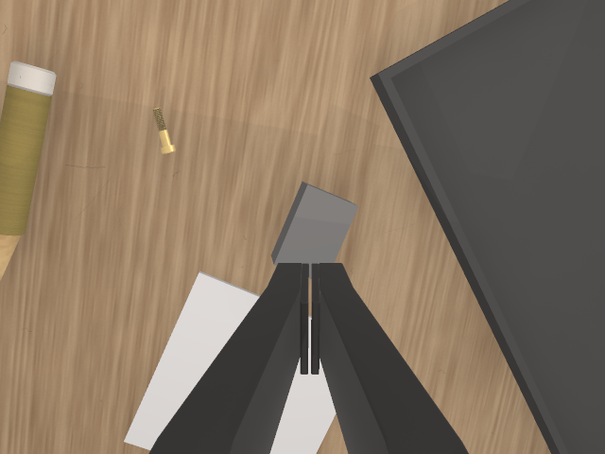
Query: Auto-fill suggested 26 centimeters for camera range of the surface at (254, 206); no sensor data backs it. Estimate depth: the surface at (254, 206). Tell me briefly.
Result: About 23.5 centimeters.
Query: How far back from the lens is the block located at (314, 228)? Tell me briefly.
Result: Roughly 22.1 centimeters from the viewpoint.
